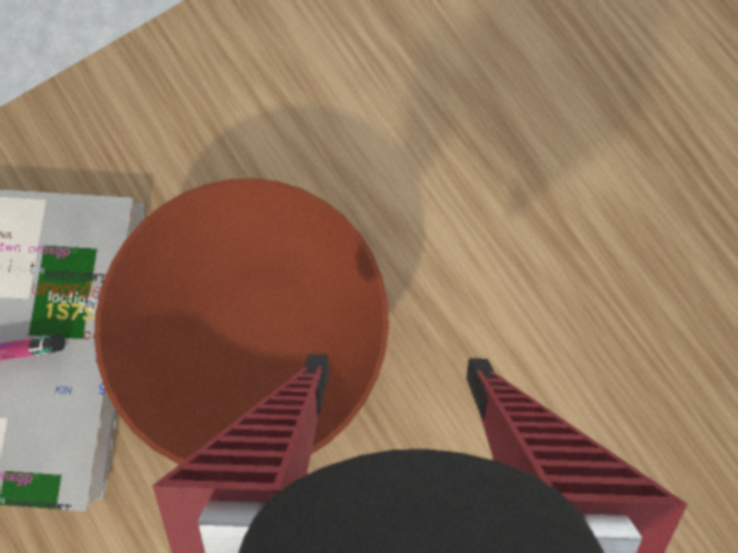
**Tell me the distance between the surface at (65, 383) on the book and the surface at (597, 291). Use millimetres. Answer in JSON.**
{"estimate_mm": 331}

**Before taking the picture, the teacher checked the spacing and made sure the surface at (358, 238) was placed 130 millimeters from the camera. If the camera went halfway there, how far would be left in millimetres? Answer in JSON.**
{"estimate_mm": 65}

